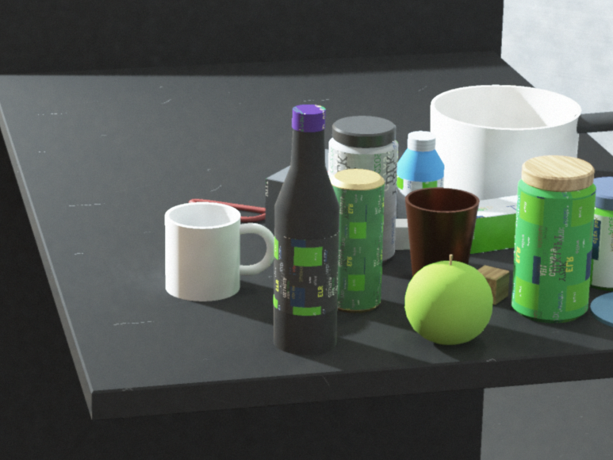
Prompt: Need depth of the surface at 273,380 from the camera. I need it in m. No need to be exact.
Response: 1.9 m

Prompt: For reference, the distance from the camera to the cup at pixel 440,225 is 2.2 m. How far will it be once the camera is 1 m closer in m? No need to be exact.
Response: 1.2 m

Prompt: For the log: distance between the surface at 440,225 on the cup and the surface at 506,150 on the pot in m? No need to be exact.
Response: 0.3 m

